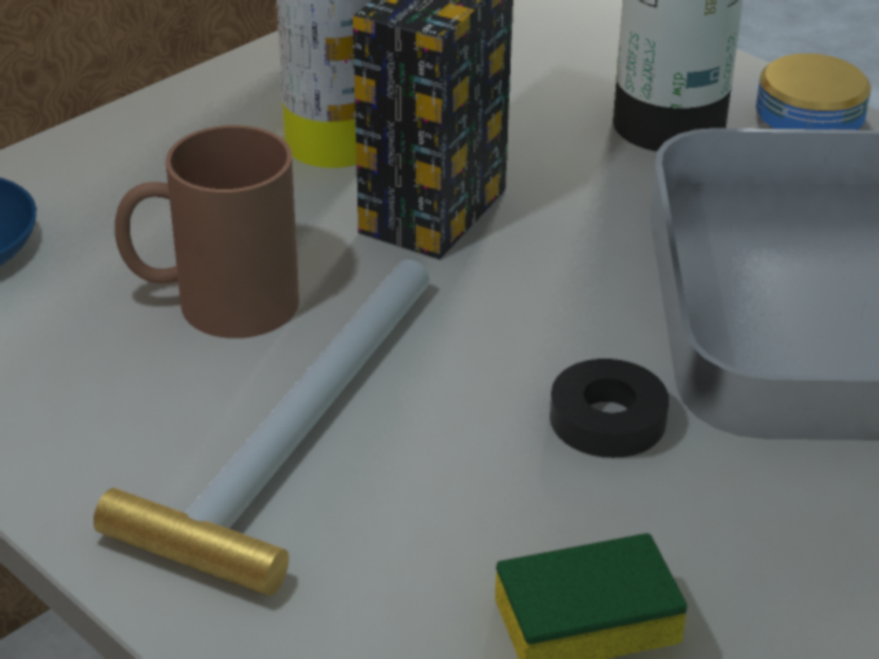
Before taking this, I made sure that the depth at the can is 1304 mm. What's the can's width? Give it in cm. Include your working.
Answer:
Distance from the camera = 130.4 cm (from the question)
Endpoints: (759, 90), (870, 93)
Size in the image = sqrt((870 - 759)^2 + (93 - 90)^2) = 111 px
Focal length ≈ 1700 px
Physical size = distance from the camera * size in the image / focal length = 130.4 * 111 / 1700 = 8.5 cm
